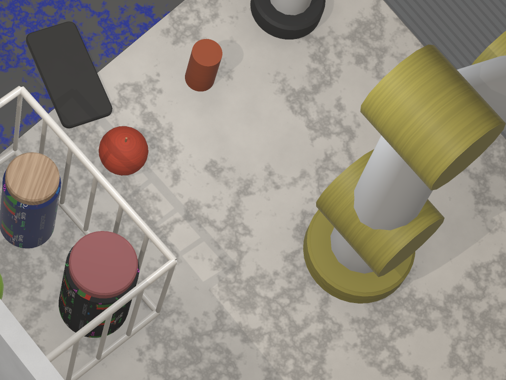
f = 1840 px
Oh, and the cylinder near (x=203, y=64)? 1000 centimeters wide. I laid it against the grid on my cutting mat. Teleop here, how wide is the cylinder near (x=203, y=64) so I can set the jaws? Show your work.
1000 centimeters can't be right, so I'll go by the picture.
Depth: about 237.2 cm
Edge pixels: (189, 61), (217, 69)
Size in the image = sqrt((217 - 189)^2 + (69 - 61)^2) = 29 px
Real size = depth * size in the image / focal length = 237.2 * 29 / 1840 = 3.7 cm
